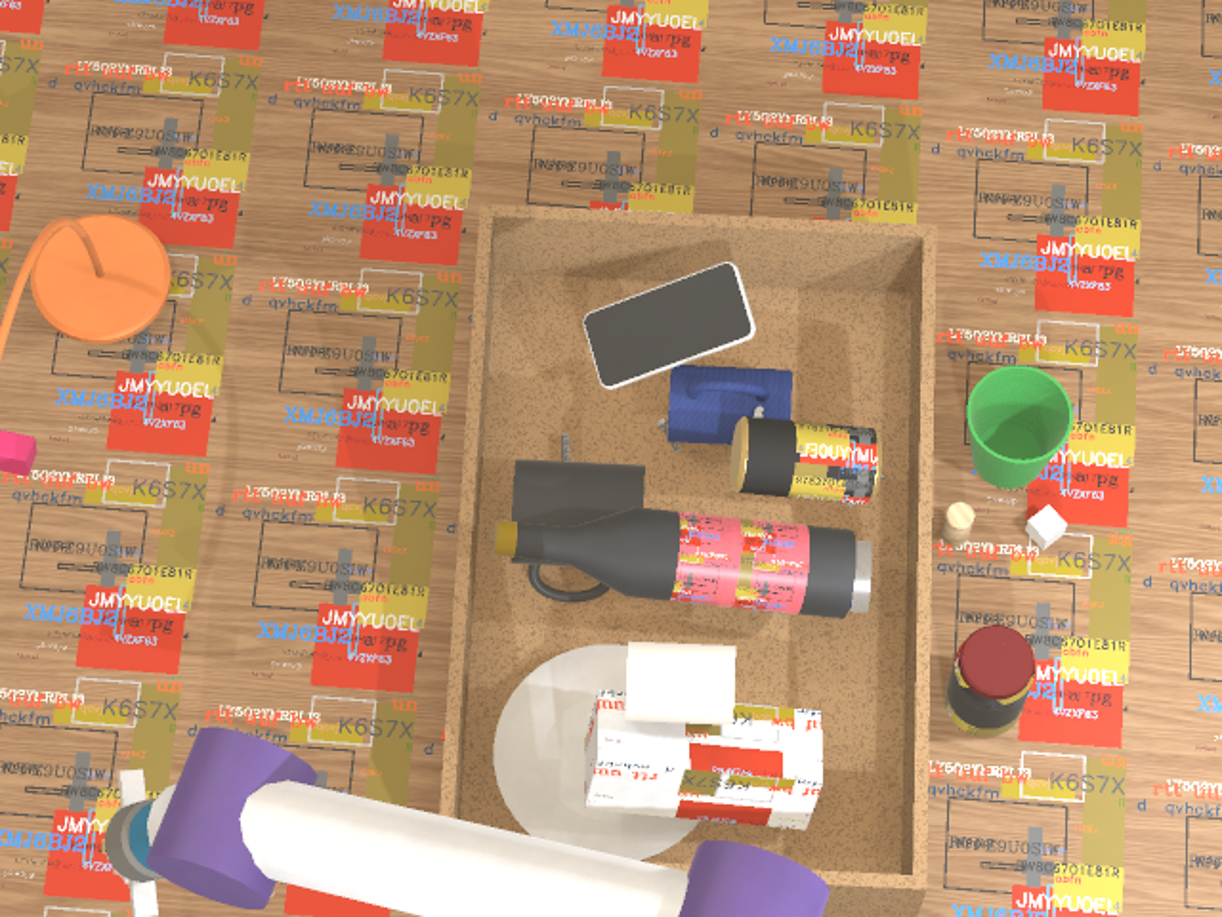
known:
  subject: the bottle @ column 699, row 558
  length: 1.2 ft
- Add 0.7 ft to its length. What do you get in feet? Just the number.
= 1.9
